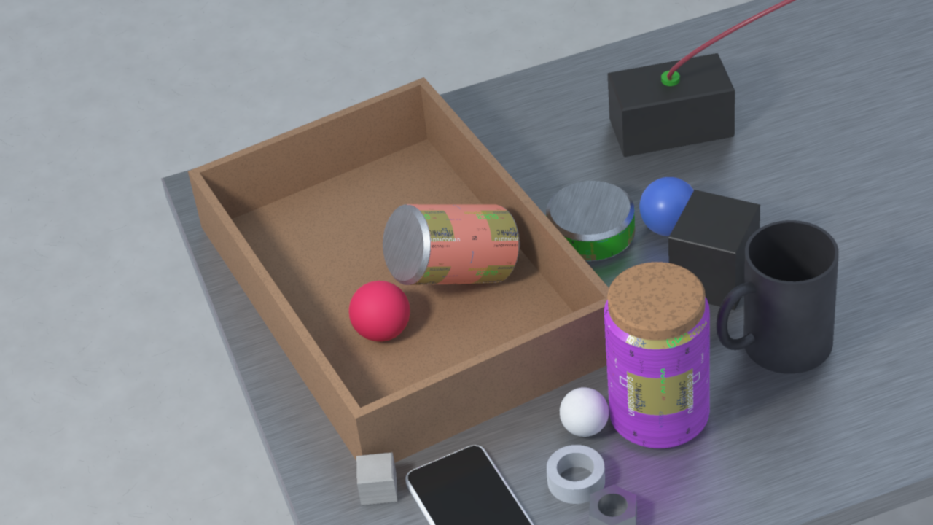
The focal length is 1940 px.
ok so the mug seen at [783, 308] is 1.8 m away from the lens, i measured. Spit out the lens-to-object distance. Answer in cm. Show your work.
Depth ≈ 180.0 cm (as stated)
Answer: 180.0 cm
